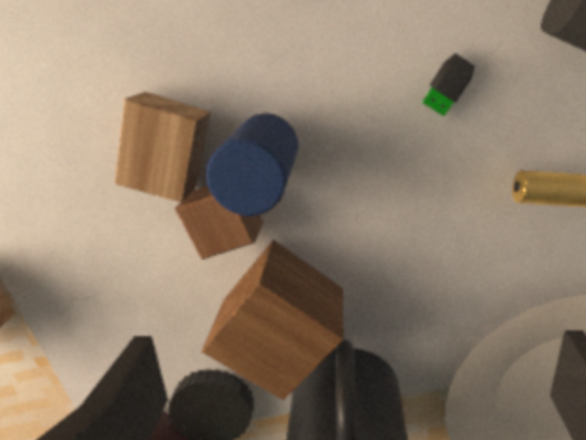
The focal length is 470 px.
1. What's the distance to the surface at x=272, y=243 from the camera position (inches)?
I'd estimate 11 in.
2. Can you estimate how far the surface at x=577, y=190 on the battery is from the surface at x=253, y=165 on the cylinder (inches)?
7 in or so.
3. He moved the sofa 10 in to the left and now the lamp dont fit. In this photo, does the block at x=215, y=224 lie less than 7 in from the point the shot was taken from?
no
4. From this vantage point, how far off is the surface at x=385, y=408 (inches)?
Looks like 10 in.
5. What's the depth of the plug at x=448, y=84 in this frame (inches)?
Maybe 9 in.
